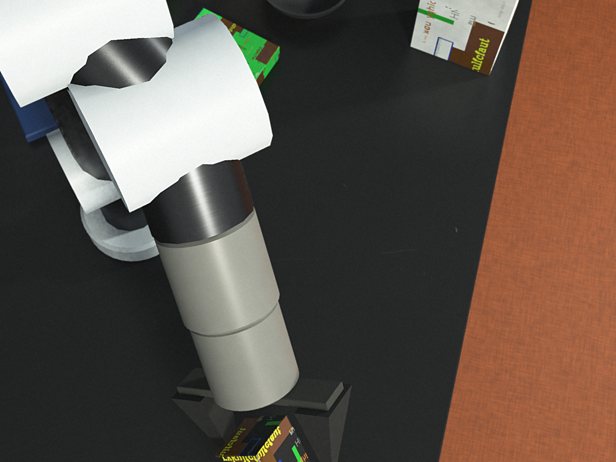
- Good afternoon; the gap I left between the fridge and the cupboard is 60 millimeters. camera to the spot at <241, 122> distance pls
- The depth is 502 millimeters.
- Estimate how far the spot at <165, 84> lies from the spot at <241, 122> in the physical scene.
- I'd say 47 millimeters.
